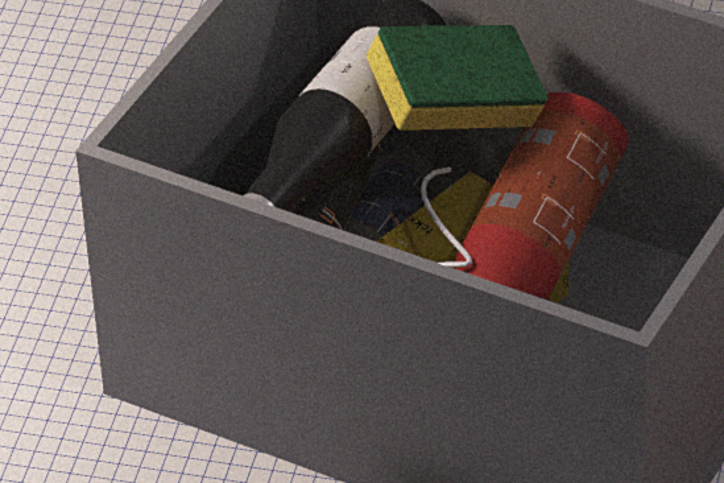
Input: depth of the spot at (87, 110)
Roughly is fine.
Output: I'd say 2.8 metres.
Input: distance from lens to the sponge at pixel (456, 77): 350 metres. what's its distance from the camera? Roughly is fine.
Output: 350 metres can't be right. It looks like about 2.5 metres.
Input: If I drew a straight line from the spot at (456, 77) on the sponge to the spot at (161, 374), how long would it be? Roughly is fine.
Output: Roughly 0.3 metres in a straight line.
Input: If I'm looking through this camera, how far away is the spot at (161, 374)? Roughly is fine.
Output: The depth is 2.5 metres.
